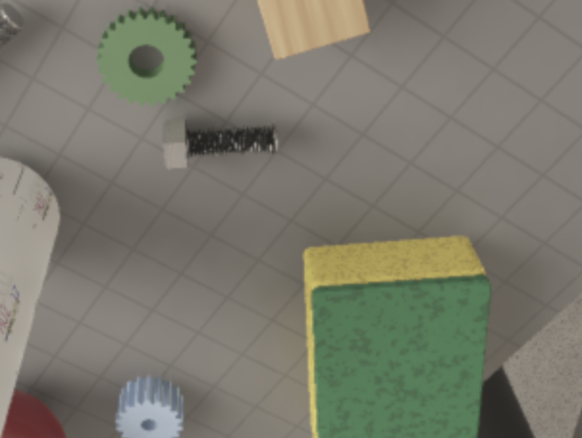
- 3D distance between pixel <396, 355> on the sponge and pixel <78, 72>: 17.3 cm
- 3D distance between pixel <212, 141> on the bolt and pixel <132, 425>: 15.4 cm
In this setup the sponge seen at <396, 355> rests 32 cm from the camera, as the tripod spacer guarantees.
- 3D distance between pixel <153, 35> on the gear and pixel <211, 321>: 13.2 cm
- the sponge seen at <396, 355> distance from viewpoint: 32 cm
